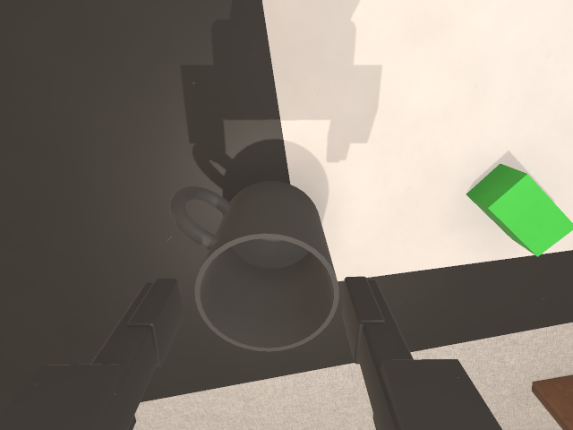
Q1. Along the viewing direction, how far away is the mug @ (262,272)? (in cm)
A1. 27.4 centimeters

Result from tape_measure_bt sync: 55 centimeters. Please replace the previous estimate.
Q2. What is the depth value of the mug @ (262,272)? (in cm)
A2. 55 centimeters

